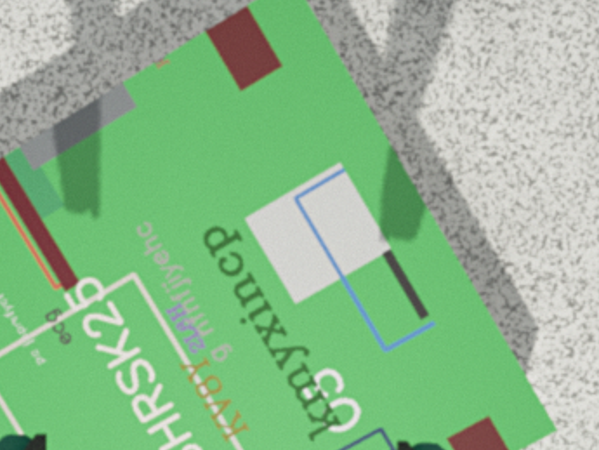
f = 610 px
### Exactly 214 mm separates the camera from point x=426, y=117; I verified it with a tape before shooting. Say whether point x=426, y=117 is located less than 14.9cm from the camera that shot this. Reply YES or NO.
NO

